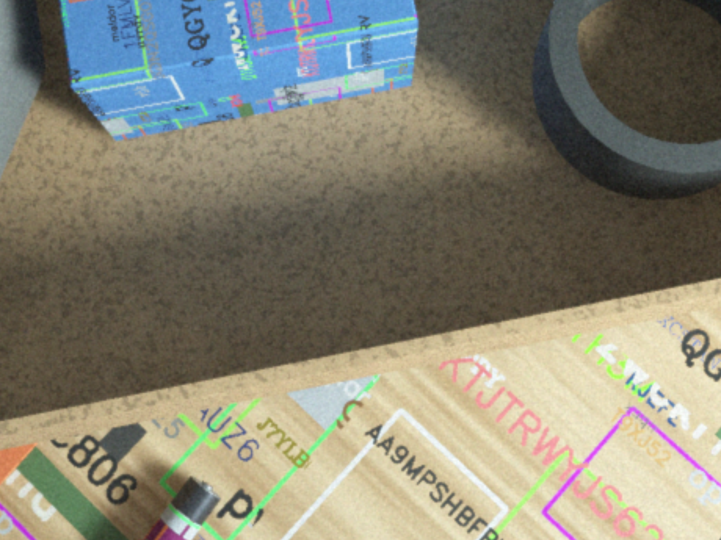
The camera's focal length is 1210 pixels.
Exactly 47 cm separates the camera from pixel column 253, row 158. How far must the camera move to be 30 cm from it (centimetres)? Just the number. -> 17
